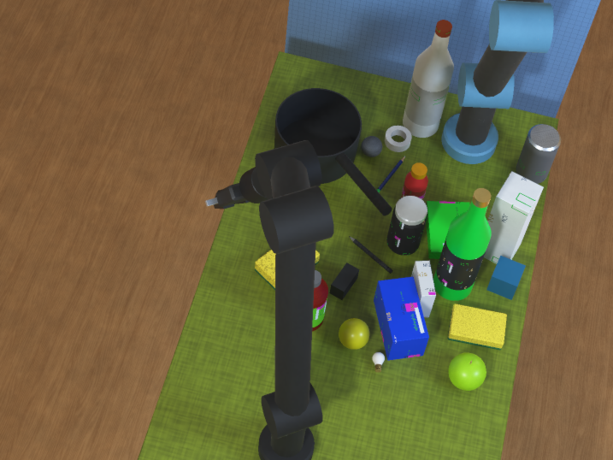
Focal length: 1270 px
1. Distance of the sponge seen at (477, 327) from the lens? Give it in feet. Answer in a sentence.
The depth is 7.7 feet.
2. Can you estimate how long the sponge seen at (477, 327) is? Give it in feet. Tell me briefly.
Maybe 0.3 feet.
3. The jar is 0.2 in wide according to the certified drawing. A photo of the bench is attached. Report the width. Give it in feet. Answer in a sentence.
About 0.2 feet, going by the photo. Is 0.2 in a typo?
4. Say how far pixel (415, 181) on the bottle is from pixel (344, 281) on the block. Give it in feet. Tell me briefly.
About 0.8 feet apart.
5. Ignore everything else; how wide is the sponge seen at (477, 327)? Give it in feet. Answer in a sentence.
My estimate is 0.2 feet.
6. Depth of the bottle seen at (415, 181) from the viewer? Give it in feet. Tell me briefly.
Estimated at 8 feet.
